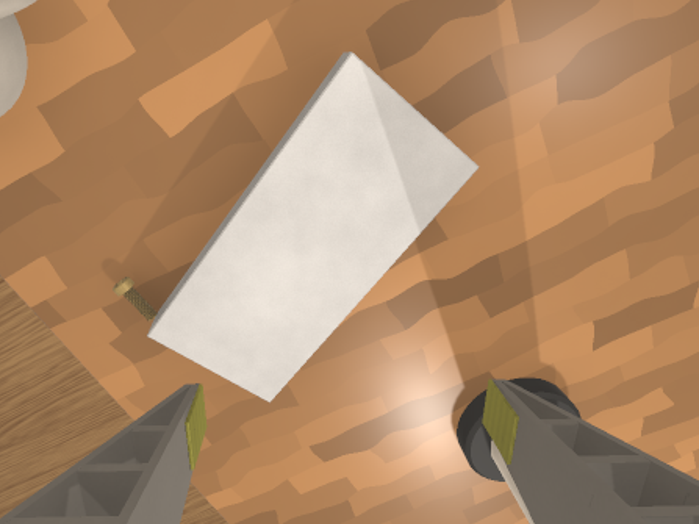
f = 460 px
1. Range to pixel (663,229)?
323 millimetres.
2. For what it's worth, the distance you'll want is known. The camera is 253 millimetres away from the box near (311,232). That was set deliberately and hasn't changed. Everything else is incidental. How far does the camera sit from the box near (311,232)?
253 millimetres.
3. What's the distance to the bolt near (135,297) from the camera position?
271 millimetres.
